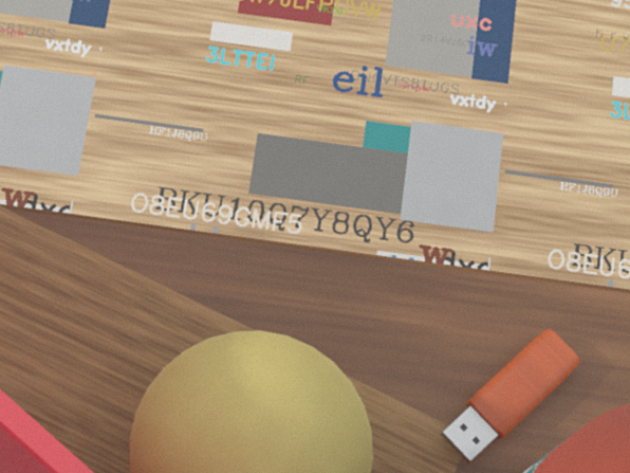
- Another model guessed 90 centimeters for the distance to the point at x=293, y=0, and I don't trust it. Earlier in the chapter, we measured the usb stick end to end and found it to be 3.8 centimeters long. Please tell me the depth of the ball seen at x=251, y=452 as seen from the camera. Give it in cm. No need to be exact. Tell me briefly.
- 35 centimeters.
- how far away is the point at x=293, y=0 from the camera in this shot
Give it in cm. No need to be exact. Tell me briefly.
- 115 centimeters, roughly.
